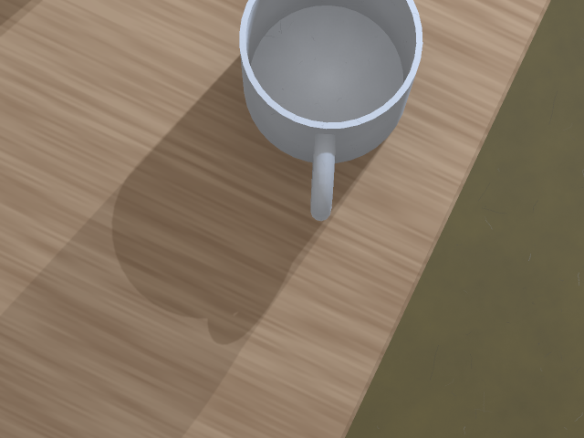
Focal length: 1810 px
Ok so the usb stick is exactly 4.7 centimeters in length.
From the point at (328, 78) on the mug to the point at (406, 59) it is 4.7 centimeters.
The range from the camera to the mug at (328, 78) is 93.5 centimeters.
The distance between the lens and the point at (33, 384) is 91.6 centimeters.
